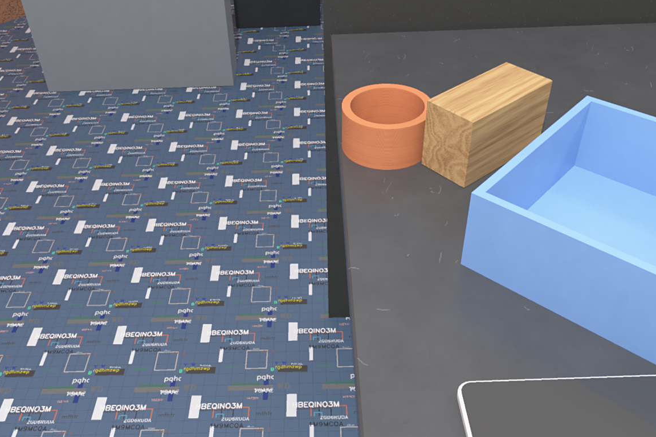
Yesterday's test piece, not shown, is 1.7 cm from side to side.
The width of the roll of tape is 8.2 cm.
